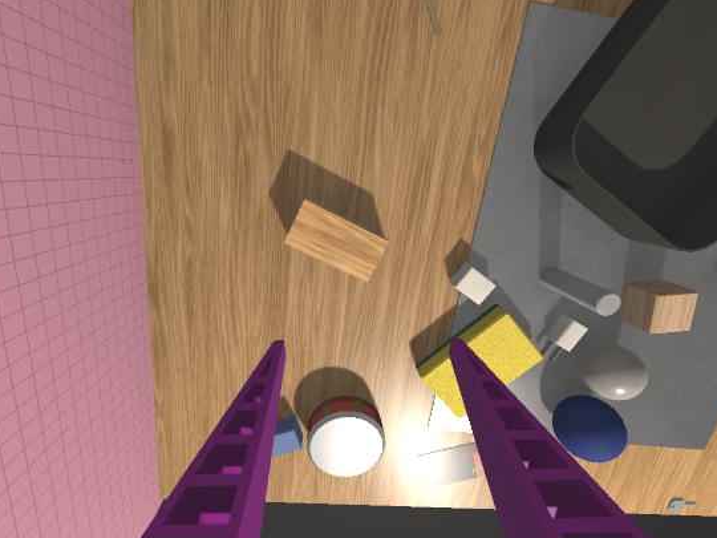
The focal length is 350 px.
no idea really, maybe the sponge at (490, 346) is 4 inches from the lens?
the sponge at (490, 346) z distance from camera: 14 inches
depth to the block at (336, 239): 12 inches
